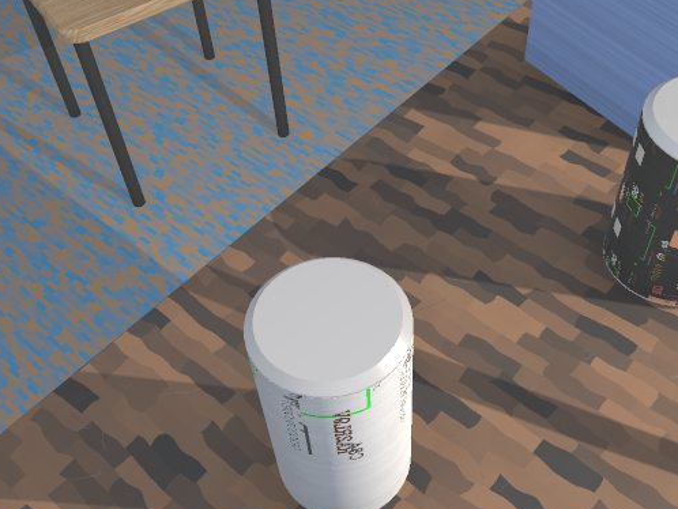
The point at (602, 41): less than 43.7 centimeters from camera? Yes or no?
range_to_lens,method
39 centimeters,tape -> Yes.
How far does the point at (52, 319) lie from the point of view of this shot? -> 121.7 centimeters.
